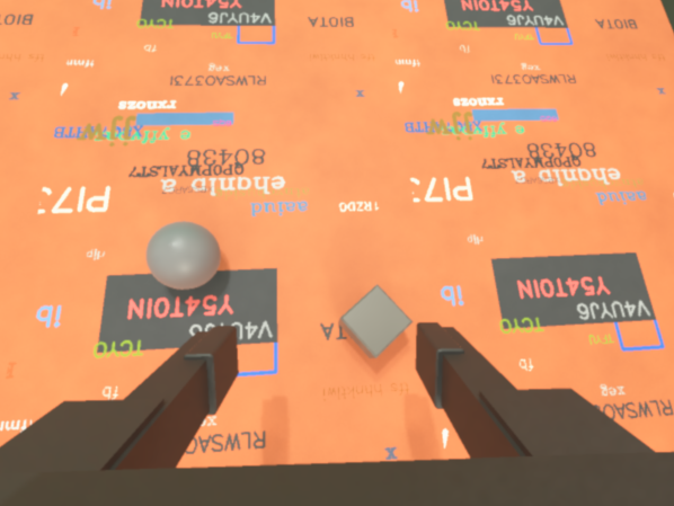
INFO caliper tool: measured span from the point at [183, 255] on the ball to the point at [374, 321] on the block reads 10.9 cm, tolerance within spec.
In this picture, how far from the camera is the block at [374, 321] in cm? 19.1
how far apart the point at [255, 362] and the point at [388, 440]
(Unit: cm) 9
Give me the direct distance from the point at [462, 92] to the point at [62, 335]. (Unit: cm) 32
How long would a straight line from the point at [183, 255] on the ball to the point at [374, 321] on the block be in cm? 10.9
